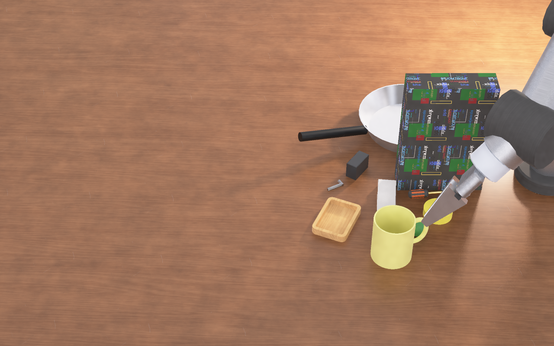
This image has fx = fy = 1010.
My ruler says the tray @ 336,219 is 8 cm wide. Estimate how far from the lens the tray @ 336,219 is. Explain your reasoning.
Physical size ≈ 8.0 cm (your figure)
Endpoints: (320, 210), (352, 228)
Apparent size = √((352 − 320)² + (228 − 210)²) = 37 px
Distance = focal length × physical size ÷ apparent size = 1010 × 8.0 ÷ 37 = 218.4 cm
